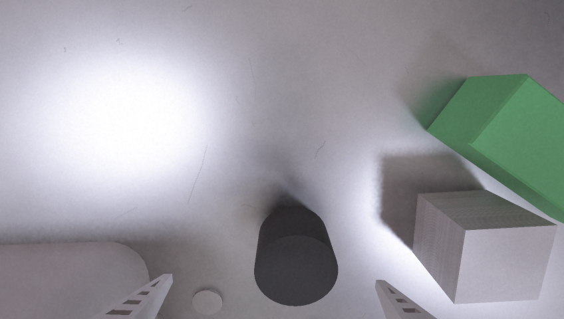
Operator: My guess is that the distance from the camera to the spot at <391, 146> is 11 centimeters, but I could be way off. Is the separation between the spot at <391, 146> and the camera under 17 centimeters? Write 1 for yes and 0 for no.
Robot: 1
